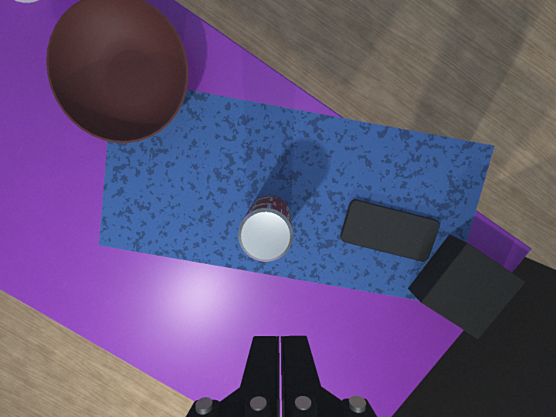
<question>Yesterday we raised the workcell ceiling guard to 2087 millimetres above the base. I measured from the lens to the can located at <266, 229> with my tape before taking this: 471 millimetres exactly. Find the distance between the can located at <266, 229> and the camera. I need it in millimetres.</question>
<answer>471 millimetres</answer>
